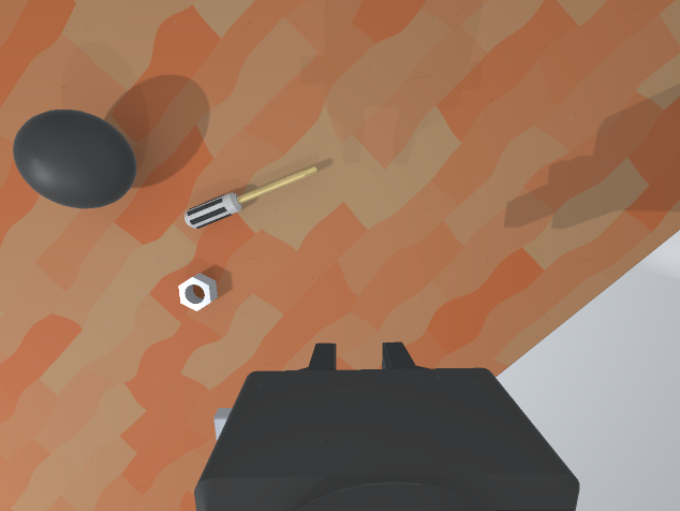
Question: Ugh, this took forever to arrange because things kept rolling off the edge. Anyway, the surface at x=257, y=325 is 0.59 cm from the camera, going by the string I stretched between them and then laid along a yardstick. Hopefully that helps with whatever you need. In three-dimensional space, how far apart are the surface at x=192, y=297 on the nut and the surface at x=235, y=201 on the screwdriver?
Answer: 9 cm.

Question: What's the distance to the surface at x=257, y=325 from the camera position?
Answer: It looks closer to 28 cm, so I'd double-check that 0.59 cm.

